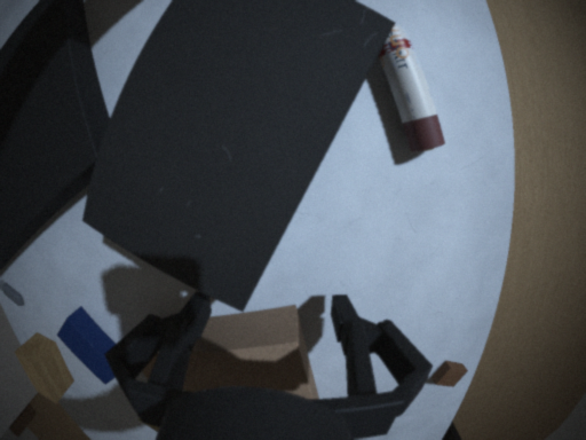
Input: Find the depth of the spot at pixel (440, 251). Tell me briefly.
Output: 0.155 m.
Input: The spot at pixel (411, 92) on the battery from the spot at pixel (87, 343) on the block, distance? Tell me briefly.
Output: roughly 0.284 m
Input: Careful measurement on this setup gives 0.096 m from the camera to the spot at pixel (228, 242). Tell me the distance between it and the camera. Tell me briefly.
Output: You said it's 0.096 m.
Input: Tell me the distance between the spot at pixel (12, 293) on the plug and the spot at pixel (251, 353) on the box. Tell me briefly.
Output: 0.286 m
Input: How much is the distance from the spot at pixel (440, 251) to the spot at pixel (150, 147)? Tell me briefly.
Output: I get 0.174 m.
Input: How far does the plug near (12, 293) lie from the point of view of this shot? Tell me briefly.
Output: It's 0.155 m away.
